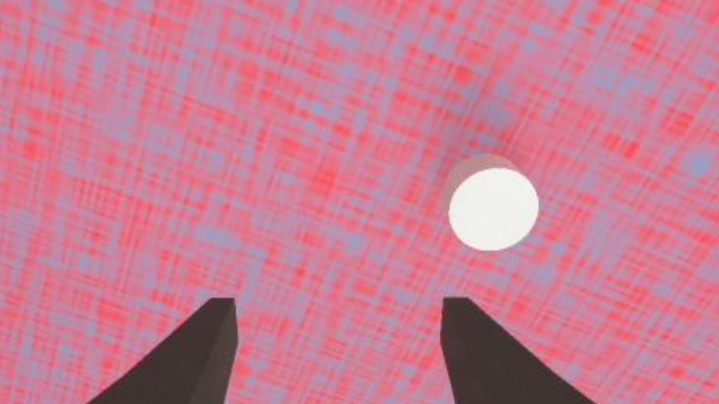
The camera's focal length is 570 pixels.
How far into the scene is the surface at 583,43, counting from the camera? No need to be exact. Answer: approx. 0.22 m
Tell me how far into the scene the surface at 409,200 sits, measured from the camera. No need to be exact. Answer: approx. 0.24 m
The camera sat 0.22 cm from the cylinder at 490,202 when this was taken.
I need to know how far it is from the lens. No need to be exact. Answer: About 0.22 m, going by the photo. Is 0.22 cm a typo?
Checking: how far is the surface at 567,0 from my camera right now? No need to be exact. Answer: approx. 0.21 m
